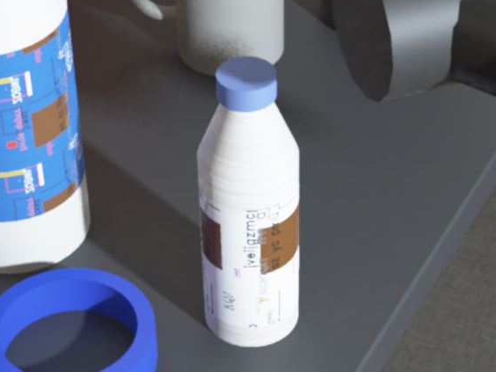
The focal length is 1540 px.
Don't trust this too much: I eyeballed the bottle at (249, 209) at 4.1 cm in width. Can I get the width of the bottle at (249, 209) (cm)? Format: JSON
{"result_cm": 5.1}
